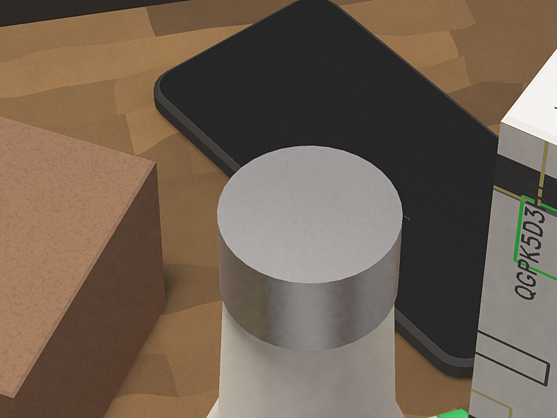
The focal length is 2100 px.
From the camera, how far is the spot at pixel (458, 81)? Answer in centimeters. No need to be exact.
69 centimeters
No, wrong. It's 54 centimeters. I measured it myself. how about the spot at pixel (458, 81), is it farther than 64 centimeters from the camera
no
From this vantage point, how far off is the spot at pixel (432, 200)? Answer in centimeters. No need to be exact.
50 centimeters
